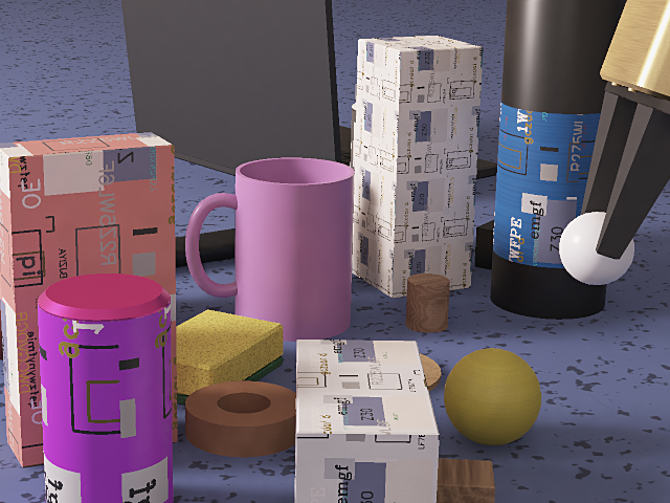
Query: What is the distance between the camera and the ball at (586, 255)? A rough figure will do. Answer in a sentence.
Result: Relative to the camera, the ball at (586, 255) sits at a depth of 29 in.
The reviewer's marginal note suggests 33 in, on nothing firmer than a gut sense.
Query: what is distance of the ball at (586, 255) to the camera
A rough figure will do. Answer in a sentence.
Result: The camera sees the ball at (586, 255) at a depth of 29 in.
